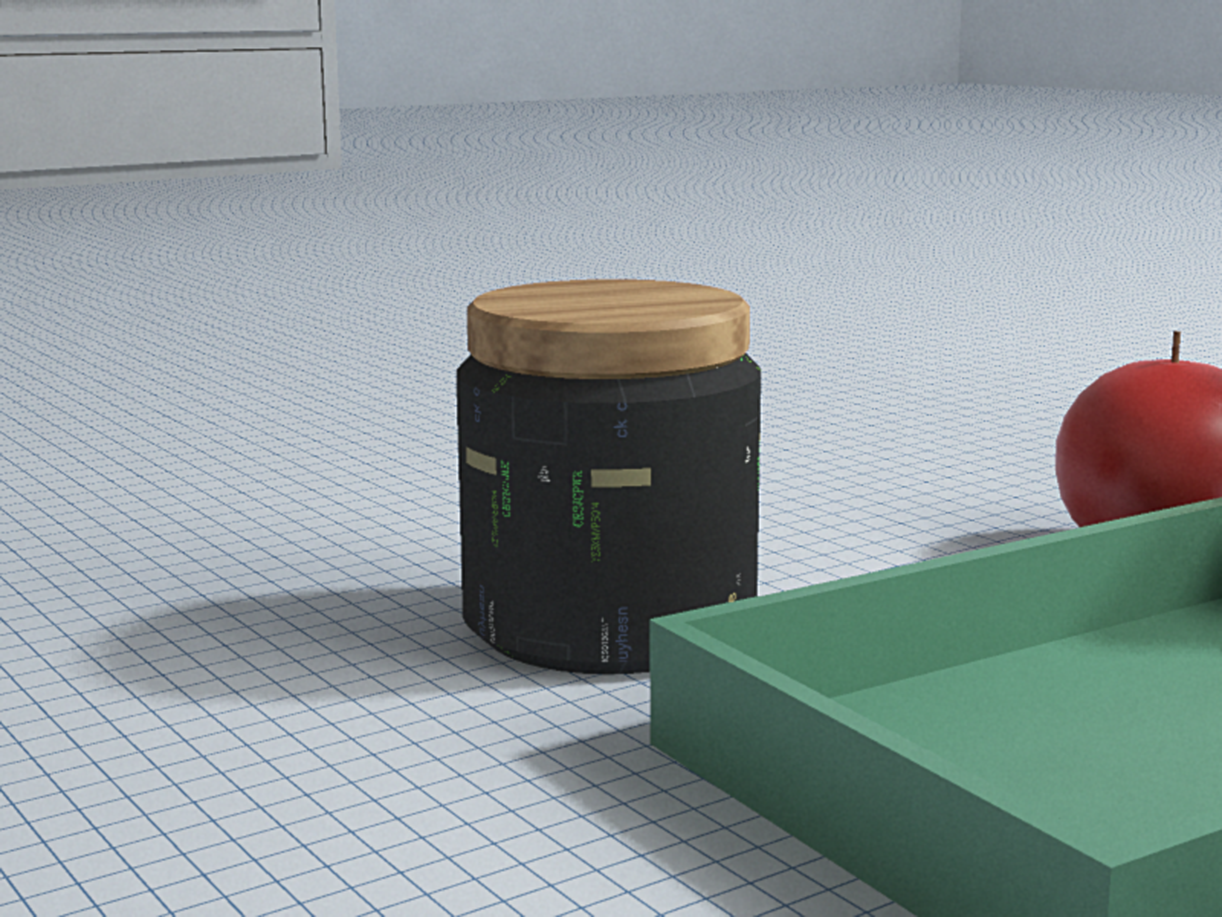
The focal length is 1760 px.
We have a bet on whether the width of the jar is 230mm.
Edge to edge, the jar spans 83mm.
